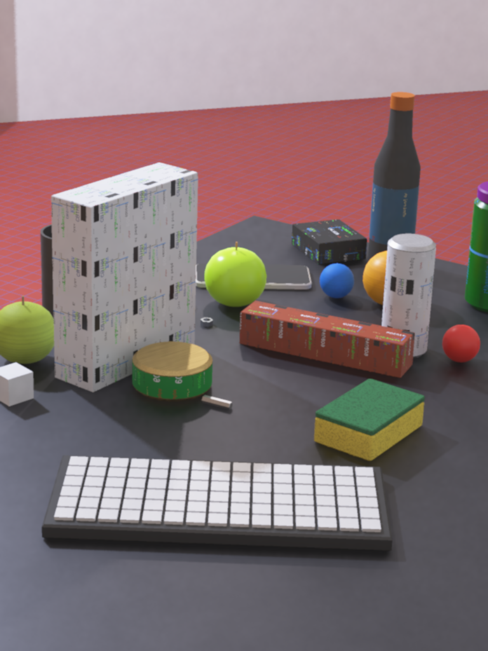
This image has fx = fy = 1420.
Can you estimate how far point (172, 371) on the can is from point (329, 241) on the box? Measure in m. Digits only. 0.5
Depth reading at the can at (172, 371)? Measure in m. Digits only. 1.5
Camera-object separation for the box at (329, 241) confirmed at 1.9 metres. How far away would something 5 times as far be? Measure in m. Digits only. 9.5
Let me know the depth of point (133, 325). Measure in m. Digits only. 1.5
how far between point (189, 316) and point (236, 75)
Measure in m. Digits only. 4.1
